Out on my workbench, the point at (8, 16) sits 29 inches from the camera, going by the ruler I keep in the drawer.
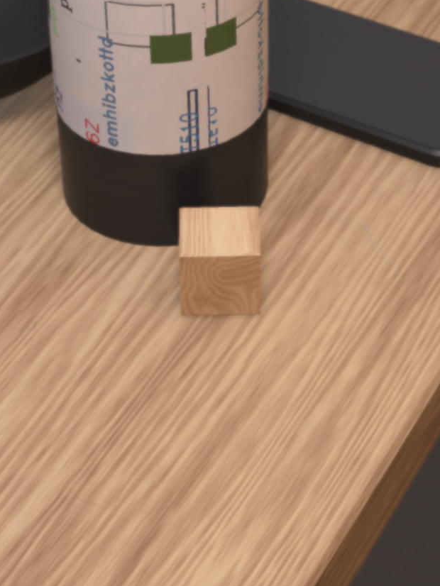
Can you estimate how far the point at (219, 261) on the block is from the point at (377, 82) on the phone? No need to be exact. 5 inches
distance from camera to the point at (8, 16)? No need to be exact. The depth is 29 inches.
